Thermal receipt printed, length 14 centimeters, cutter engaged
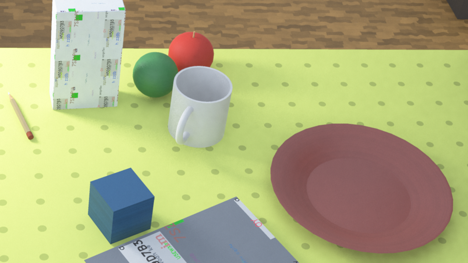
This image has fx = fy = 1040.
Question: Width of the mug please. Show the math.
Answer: Distance ≈ 144.3 cm
Endpoints: (170, 102), (228, 111)
Span in pixels = √((228 - 170)² + (111 - 102)²) = 59 px
Physical span = distance · span in pixels / focal length = 144.3 · 59 / 1040 = 8.2 cm
